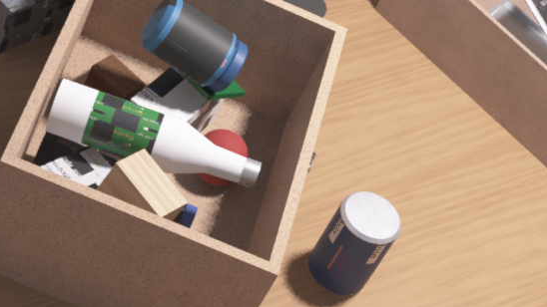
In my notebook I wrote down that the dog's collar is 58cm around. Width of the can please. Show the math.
Distance ≈ 187.2 cm
Endpoints: (327, 225), (380, 261)
Size in the image = √((380 - 327)² + (261 - 225)²) = 64 px
Focal length ≈ 1660 px
Physical size = distance × size in the image / focal length = 187.2 × 64 / 1660 = 7.2 cm
